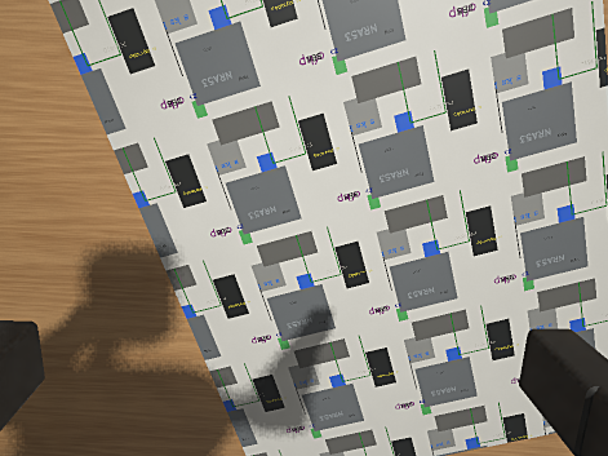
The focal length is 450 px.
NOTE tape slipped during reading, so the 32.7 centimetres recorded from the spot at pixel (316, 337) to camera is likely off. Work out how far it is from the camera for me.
roughly 23.4 centimetres
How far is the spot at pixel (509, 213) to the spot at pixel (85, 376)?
roughly 23.1 centimetres
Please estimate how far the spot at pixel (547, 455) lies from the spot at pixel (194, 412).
roughly 20.1 centimetres
